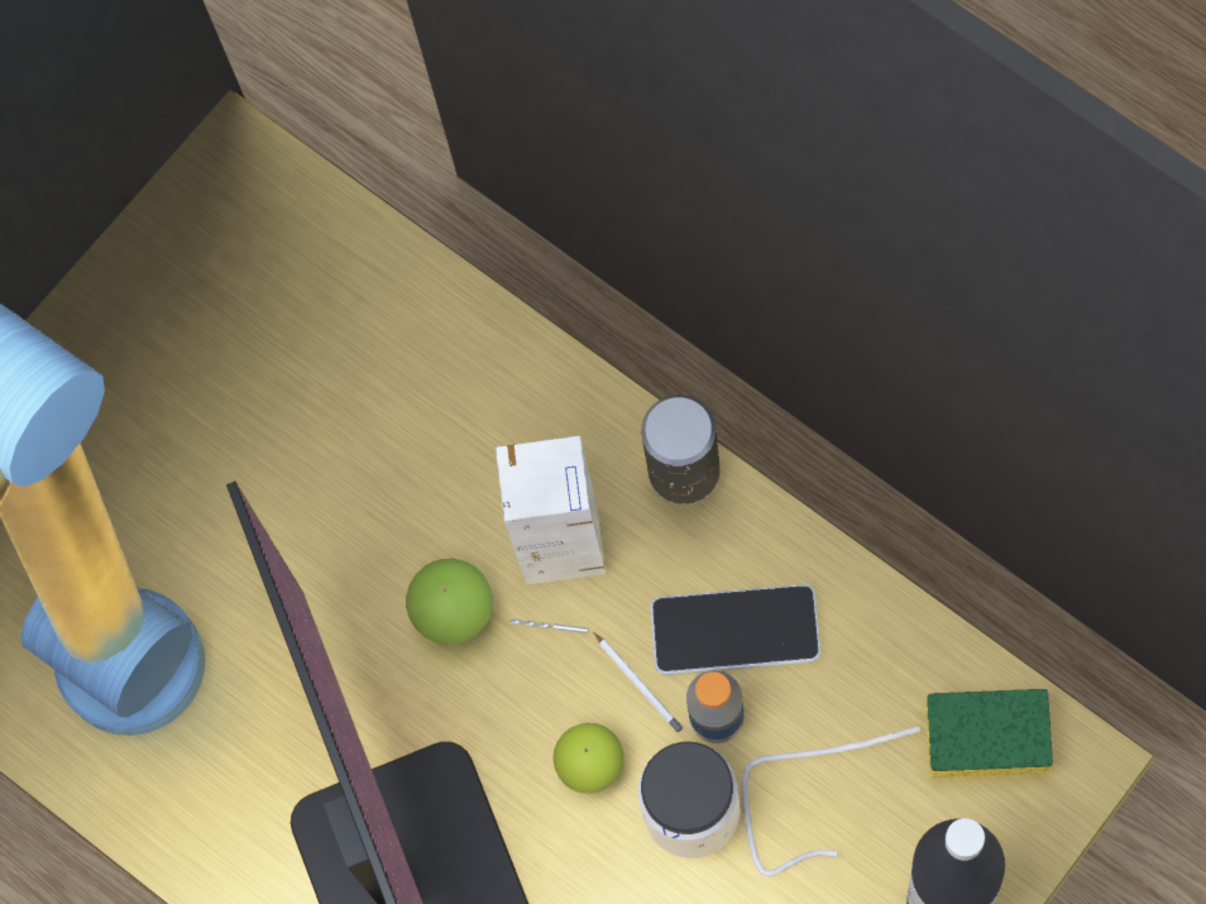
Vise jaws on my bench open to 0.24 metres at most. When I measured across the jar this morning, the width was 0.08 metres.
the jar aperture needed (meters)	0.08
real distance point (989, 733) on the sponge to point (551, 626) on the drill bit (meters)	0.39
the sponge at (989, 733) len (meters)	0.1
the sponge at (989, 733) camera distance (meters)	2.54
